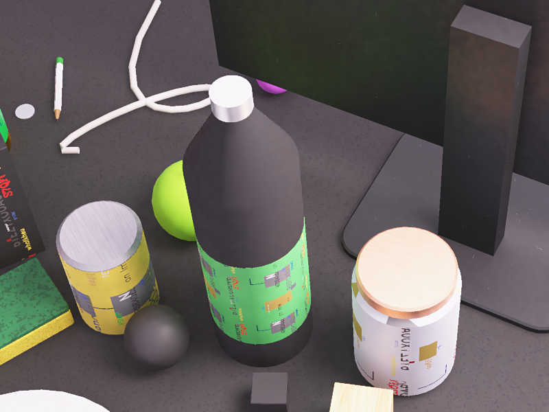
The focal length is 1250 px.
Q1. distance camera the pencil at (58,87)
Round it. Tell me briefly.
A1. Relative to the camera, the pencil at (58,87) sits at a depth of 131 cm.

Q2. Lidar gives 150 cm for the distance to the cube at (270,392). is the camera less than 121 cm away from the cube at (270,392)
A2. No.

